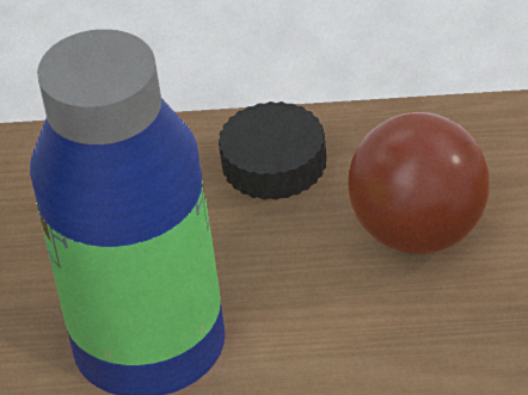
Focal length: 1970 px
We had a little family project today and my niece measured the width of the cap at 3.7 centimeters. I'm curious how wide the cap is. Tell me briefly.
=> The answer is 3.7 centimeters.
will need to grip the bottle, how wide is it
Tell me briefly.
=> 4.9 centimeters wide.
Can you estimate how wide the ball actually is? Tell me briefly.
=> 4.7 centimeters
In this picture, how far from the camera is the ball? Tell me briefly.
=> 63.7 centimeters.
